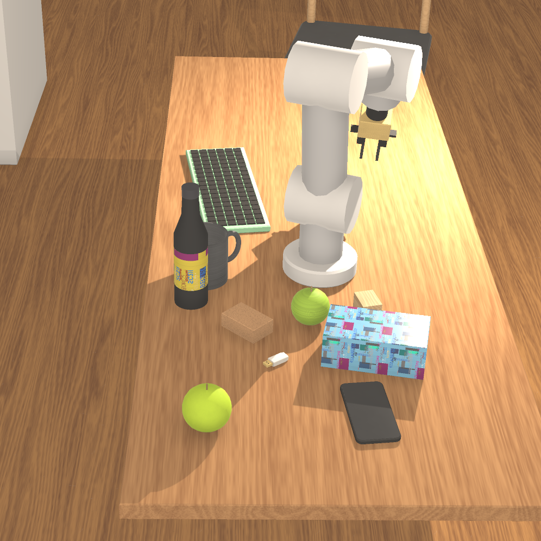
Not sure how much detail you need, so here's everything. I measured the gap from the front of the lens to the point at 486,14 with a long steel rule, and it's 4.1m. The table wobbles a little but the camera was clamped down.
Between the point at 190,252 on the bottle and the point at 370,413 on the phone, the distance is 0.32m.
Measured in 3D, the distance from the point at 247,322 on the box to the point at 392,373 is 0.2m.
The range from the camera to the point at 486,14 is 4.1m.
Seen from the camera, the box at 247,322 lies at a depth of 1.51m.
